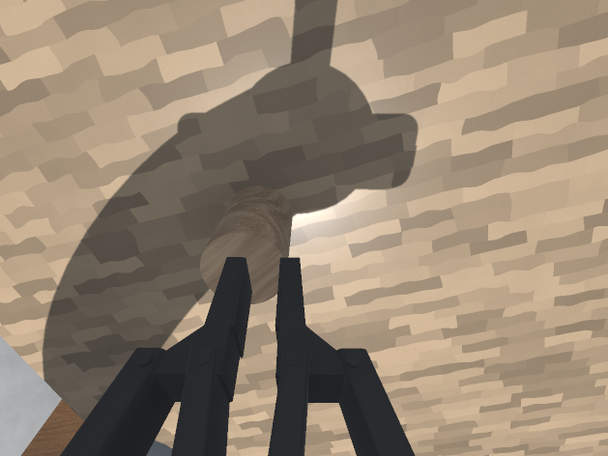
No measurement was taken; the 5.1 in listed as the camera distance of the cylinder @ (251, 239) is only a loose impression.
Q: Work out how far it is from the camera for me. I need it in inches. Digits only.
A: 5
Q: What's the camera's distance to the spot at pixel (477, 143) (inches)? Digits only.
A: 6.3
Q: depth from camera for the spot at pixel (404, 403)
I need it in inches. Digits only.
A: 10
